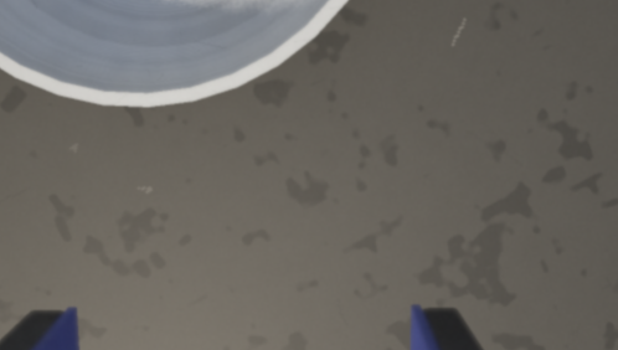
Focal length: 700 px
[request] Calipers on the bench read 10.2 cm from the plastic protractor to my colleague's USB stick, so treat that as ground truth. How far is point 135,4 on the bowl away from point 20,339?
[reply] My estimate is 10.1 cm.
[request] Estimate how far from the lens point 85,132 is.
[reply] Close to 19.1 cm.
